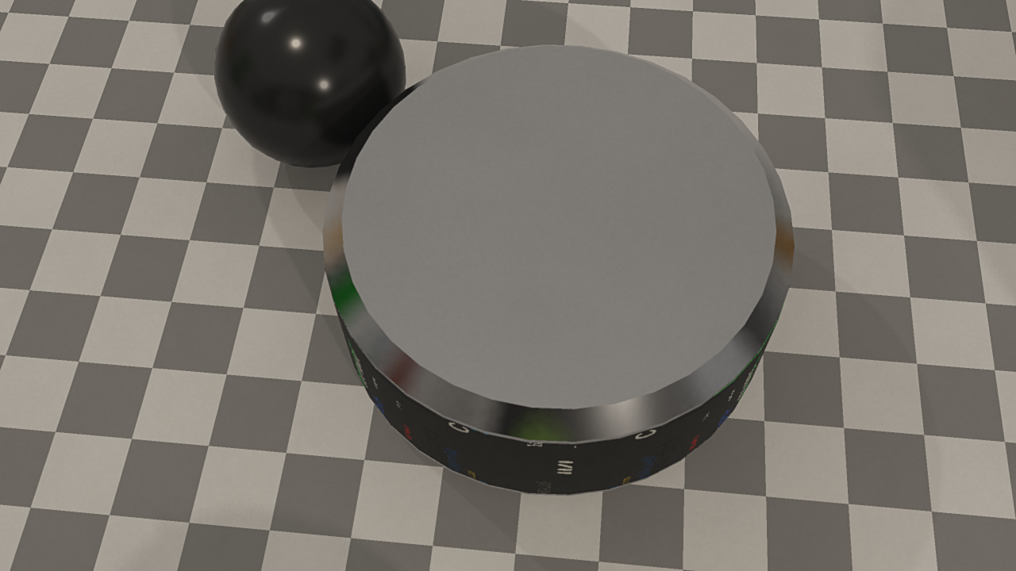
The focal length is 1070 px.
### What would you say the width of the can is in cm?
8.3 cm

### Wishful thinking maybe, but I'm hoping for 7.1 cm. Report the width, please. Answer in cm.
8.3 cm

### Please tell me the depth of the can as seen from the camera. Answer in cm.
18.4 cm

